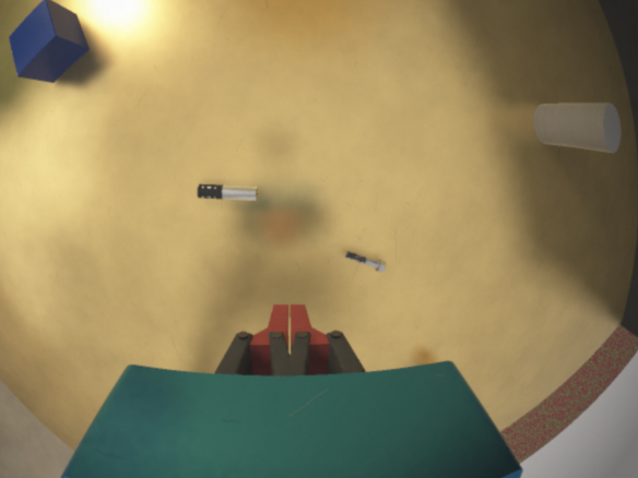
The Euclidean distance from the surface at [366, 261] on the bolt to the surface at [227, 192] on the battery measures 12.1 cm.
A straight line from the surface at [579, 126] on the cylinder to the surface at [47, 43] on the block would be 42.5 cm long.
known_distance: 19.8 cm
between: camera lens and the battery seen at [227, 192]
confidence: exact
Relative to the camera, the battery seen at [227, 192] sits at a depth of 19.8 cm.
